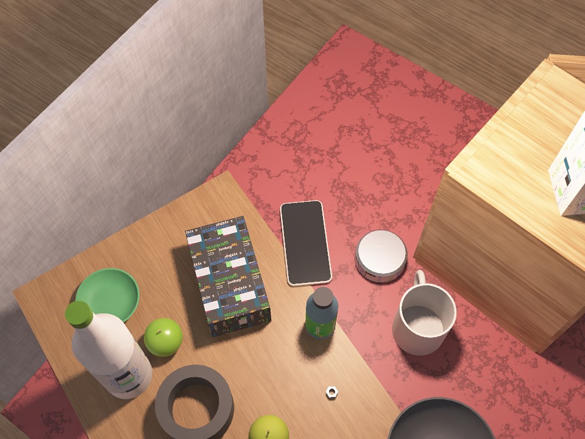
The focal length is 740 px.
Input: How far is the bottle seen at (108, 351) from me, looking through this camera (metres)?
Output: 0.962 m
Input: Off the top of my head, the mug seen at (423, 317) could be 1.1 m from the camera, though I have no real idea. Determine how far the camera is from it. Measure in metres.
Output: 1.196 m
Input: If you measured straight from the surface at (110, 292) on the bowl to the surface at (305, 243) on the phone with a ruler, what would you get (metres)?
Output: 0.332 m
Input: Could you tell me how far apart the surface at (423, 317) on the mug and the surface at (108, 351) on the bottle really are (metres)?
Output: 0.509 m
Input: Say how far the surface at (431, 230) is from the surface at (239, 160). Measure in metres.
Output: 0.39 m
